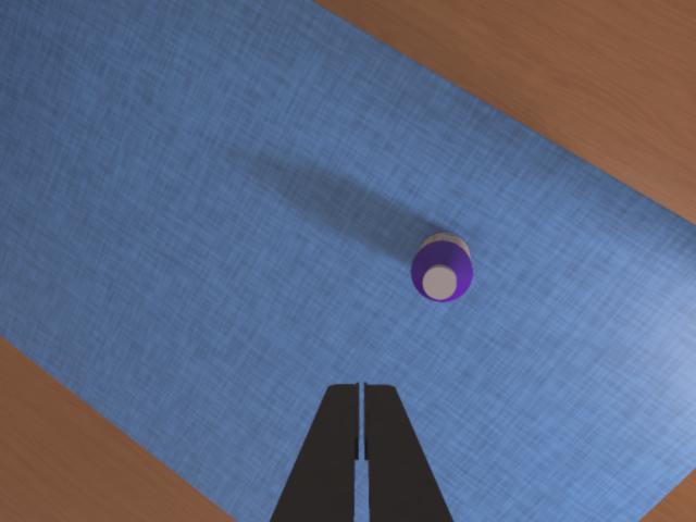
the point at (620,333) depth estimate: 50.4 centimeters.
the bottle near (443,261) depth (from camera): 40 centimeters.
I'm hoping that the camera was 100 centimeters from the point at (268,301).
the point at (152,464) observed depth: 171.6 centimeters.
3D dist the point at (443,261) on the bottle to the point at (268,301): 30.5 centimeters.
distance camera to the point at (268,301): 61.4 centimeters.
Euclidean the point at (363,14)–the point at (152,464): 183.9 centimeters.
